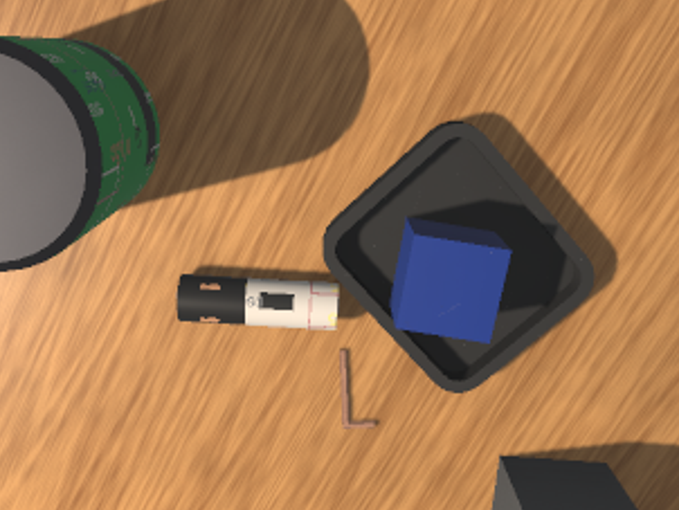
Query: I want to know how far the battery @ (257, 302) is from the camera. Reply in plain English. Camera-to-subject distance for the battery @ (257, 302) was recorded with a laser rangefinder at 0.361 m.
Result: 0.361 m from the camera.
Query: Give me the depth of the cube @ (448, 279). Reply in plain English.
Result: 0.339 m from the camera.
